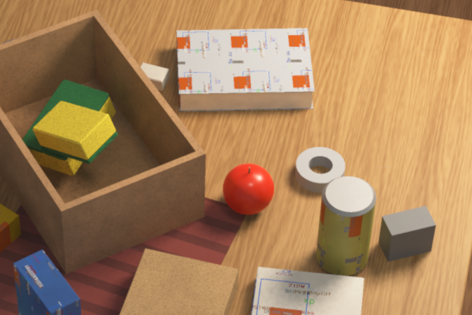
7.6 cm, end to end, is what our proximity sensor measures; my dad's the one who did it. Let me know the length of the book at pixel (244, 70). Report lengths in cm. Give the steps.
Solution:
Distance from the camera ≈ 233.3 cm
Edge pixels: (178, 71), (311, 68)
Size in the image = √((311 - 178)² + (71 - 68)²) = 133 px
Focal length ≈ 1700 px
Actual size = distance from the camera · size in the image / focal length = 233.3 · 133 / 1700 = 18.3 cm
